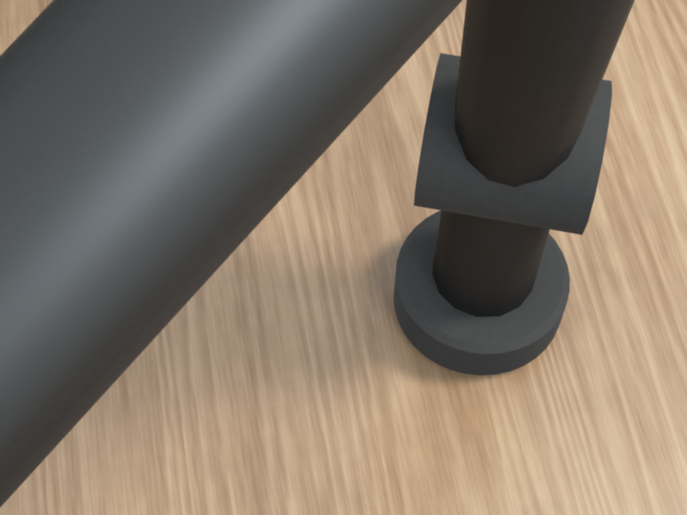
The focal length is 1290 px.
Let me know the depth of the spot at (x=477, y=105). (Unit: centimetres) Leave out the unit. 51.4
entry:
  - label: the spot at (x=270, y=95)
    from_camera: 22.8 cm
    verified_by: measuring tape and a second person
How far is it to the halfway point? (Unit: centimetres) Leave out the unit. 11.4
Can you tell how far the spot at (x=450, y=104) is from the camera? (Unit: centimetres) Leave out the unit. 58.4
